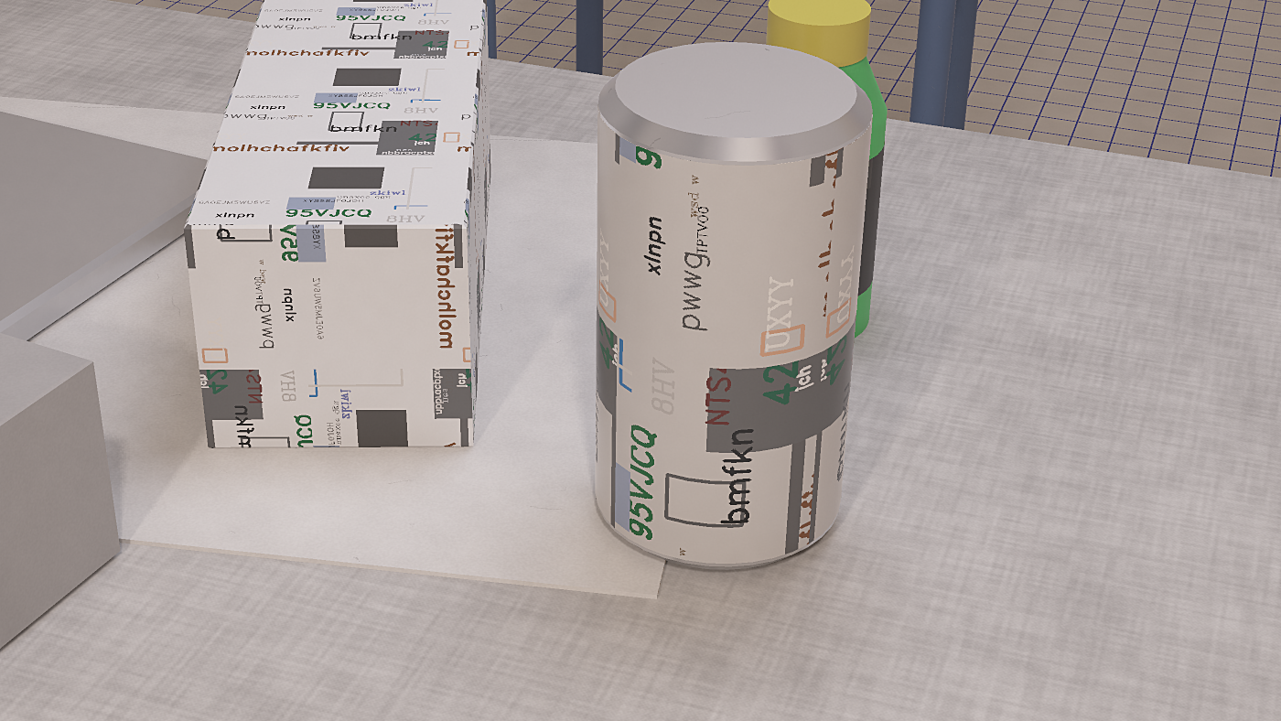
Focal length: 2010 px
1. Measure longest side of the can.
133 millimetres.
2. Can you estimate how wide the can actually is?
64 millimetres.
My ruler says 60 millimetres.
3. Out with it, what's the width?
60 millimetres.
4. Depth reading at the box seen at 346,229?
495 millimetres.
